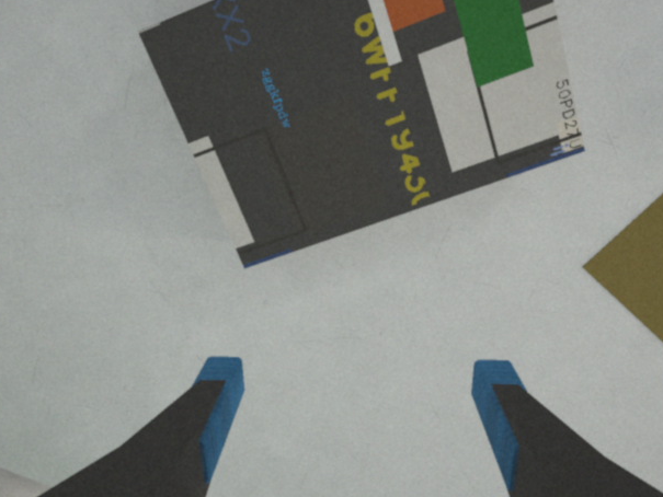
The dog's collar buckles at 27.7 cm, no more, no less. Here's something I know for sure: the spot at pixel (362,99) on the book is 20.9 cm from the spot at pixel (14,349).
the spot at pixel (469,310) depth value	21.9 cm.
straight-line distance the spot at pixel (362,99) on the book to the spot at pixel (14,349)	20.9 cm.
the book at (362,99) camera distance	16.6 cm.
